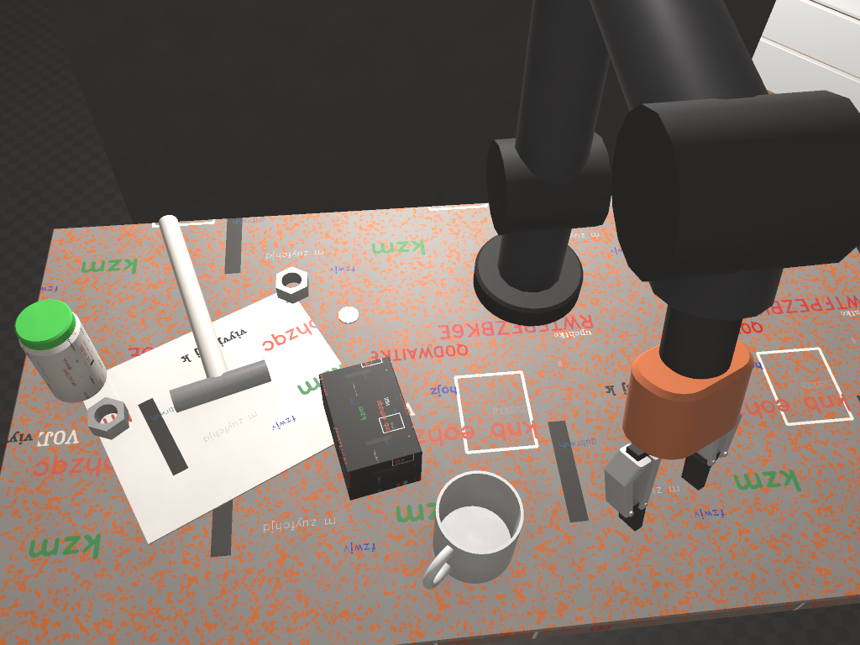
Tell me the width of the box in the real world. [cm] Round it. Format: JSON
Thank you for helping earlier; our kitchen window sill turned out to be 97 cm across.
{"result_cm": 8}
